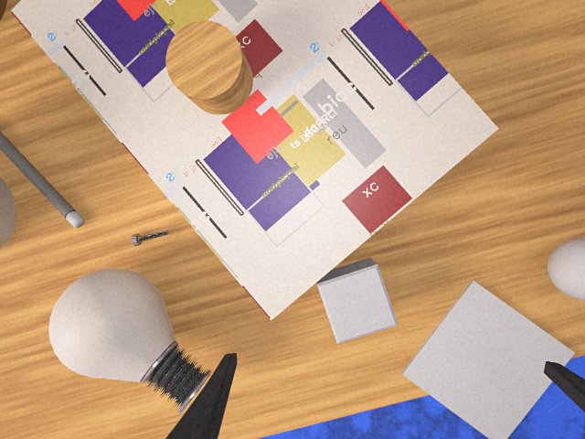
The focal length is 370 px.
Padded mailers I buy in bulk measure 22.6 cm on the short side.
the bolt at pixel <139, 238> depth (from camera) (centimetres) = 21.9
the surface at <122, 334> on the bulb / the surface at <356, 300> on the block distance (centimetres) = 11.3
